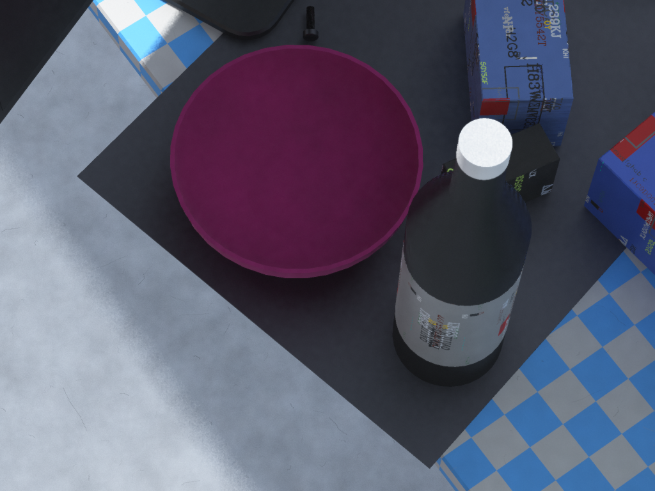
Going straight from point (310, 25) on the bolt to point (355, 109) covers 8 cm.
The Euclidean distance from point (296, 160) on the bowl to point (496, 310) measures 24 cm.
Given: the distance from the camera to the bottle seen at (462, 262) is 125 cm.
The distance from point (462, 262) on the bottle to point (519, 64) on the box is 24 cm.
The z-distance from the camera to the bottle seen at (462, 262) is 125 cm.
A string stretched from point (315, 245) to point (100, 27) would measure 94 cm.
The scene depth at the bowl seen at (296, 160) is 149 cm.
